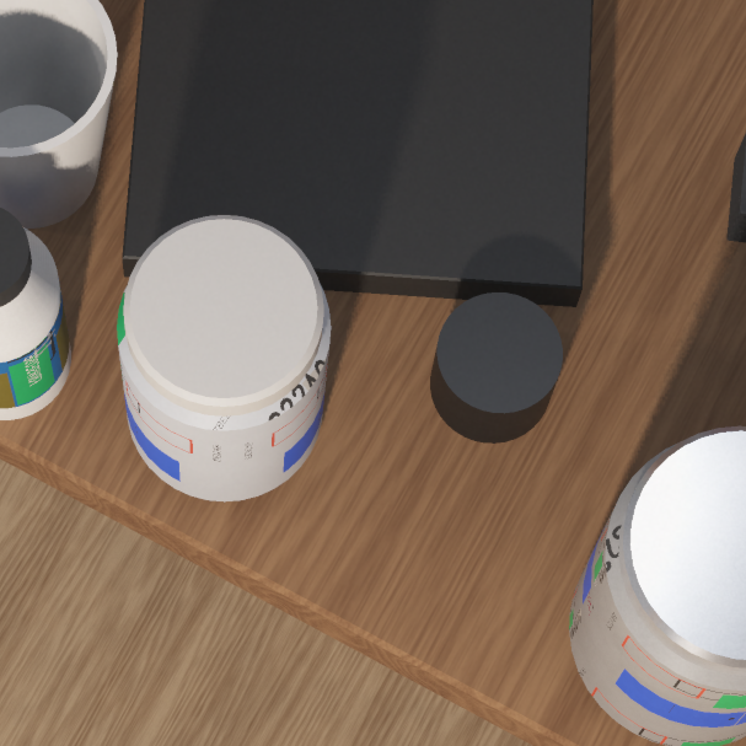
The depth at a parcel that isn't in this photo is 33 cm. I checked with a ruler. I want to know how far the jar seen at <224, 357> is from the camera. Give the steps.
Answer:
Physical size ≈ 6.3 cm
Edge pixels: (119, 358), (327, 358)
Size in the image = 327 − 119 = 208 px
Focal length ≈ 3140 px
Distance from the camera = focal length × physical size / size in the image = 3140 × 6.3 / 208 = 95.1 cm
